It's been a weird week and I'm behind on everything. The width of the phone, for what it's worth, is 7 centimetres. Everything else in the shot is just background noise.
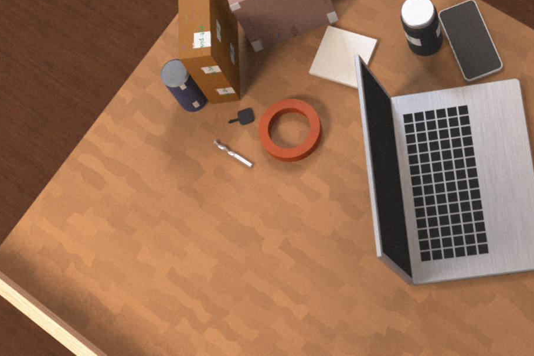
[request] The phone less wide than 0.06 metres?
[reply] No.
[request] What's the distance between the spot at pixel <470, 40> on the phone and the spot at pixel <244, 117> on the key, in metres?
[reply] Approx. 0.42 metres.
